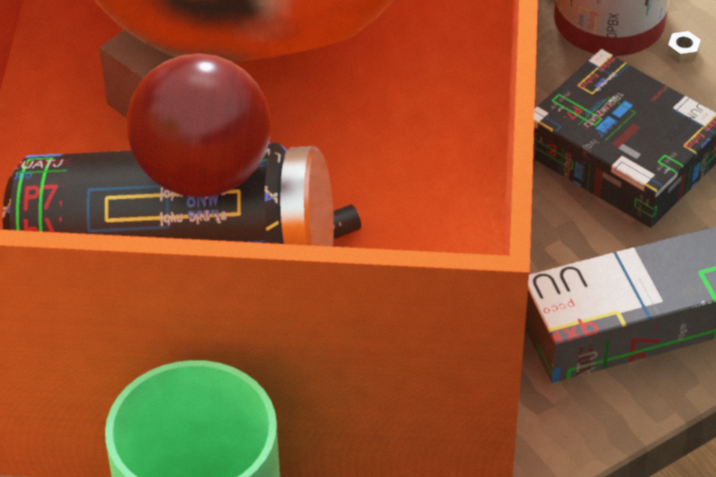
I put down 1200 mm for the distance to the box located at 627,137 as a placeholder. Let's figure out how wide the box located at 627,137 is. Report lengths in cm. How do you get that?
Depth ≈ 115.3 cm
Opposite edges: (552, 92), (699, 180)
Apparent span = √((699 - 552)² + (180 - 92)²) = 171 px
Focal length ≈ 2140 px
True span = depth × apparent span / focal length = 115.3 × 171 / 2140 = 9.2 cm
